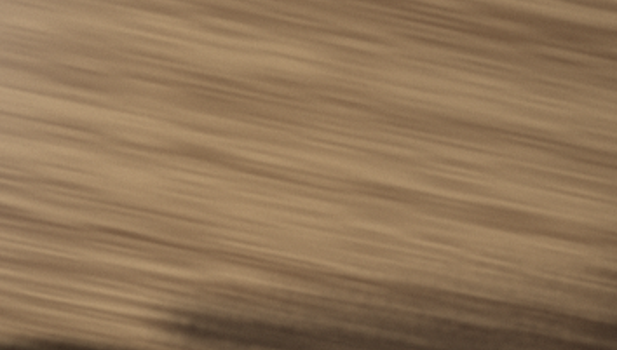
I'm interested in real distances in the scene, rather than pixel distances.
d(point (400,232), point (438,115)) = 1 inch
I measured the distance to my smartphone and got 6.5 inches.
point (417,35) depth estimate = 7 inches
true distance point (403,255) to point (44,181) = 3 inches
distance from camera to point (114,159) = 7 inches
